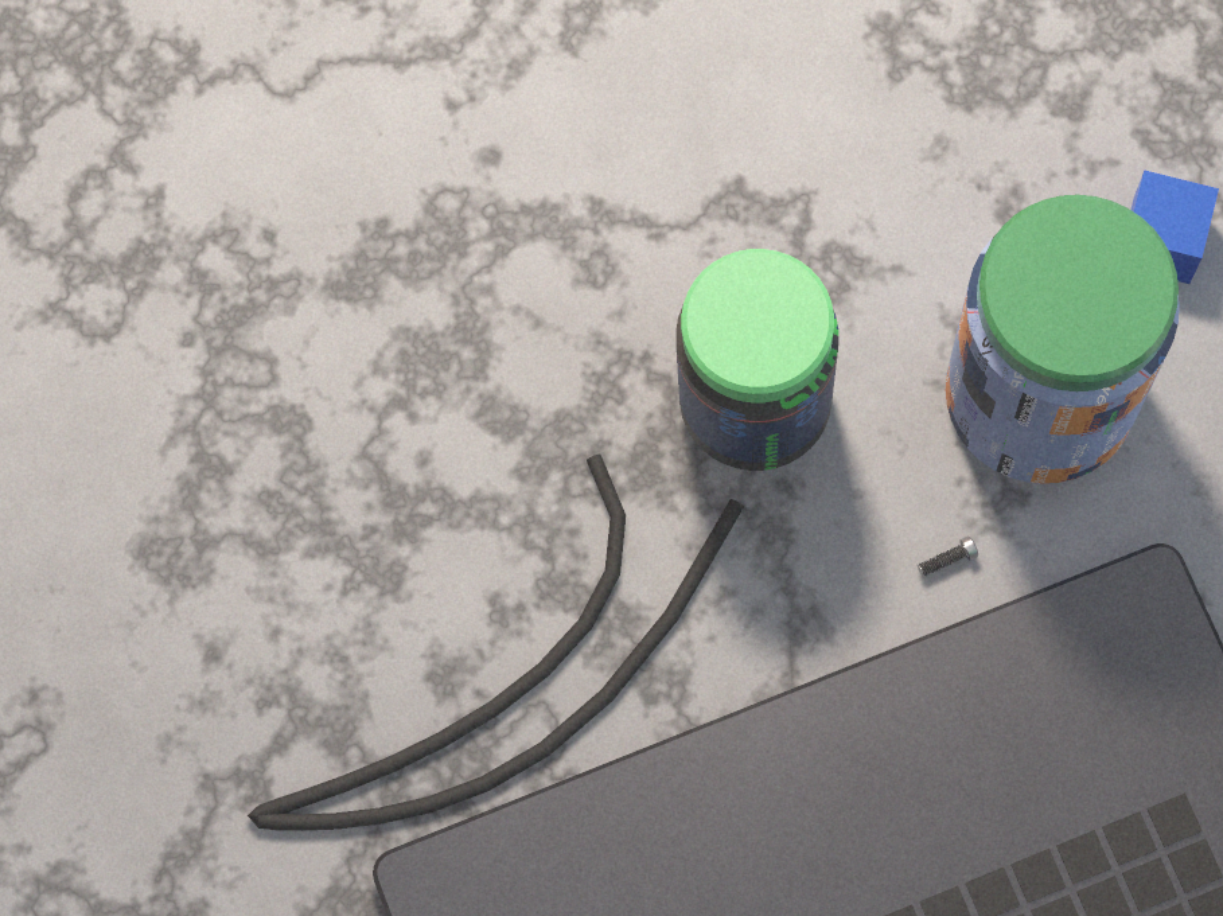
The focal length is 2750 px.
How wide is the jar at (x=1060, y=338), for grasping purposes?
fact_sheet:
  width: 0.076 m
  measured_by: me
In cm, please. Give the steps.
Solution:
True size ≈ 7.6 cm, as given
Answer: 7.6 cm
